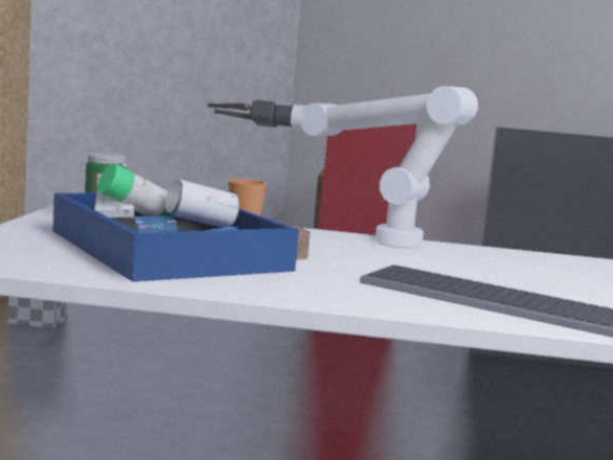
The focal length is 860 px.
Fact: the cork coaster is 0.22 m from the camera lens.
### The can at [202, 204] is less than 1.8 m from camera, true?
yes

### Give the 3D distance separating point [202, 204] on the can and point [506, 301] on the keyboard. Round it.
~0.6 m

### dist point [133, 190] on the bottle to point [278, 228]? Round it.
~0.3 m

